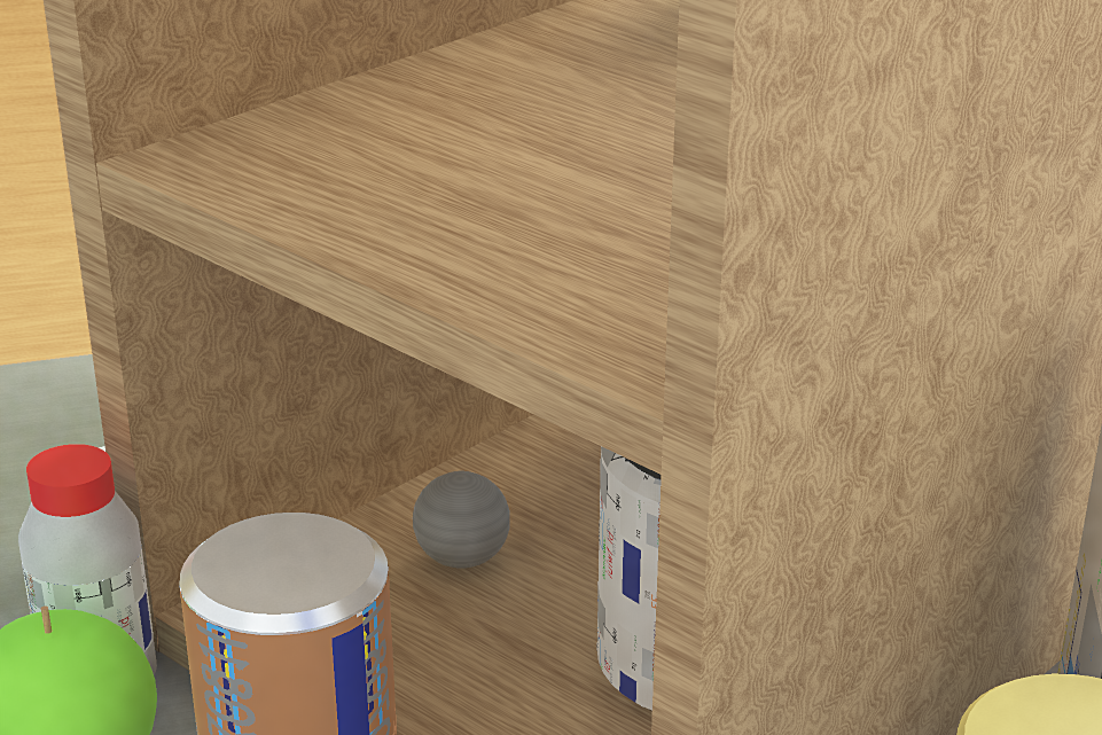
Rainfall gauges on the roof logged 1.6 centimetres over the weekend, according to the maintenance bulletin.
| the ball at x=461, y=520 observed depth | 80 centimetres |
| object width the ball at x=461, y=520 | 4 centimetres |
